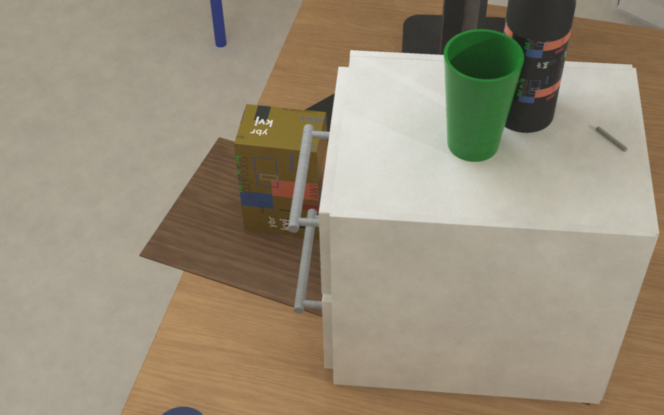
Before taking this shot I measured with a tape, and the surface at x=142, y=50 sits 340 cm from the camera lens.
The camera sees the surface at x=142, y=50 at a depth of 340 cm.
